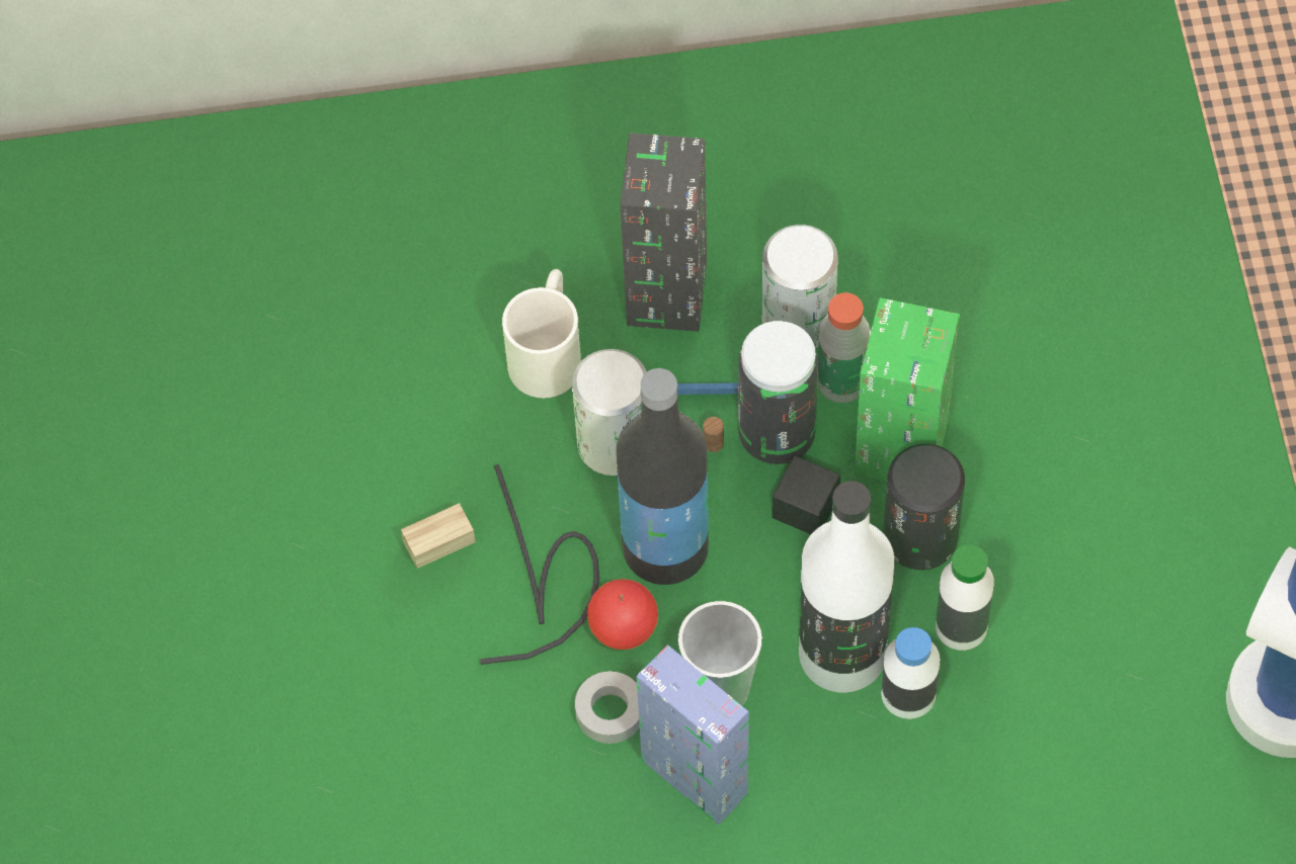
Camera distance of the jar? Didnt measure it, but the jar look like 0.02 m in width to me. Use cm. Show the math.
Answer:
Actual span ≈ 6.7 cm
Edge pixels: (738, 392), (816, 392)
Span in the image = 816 - 738 = 78 px
Focal length ≈ 3720 px
Depth = focal length · actual span / span in the image = 3720 · 6.7 / 78 = 319.5 cm
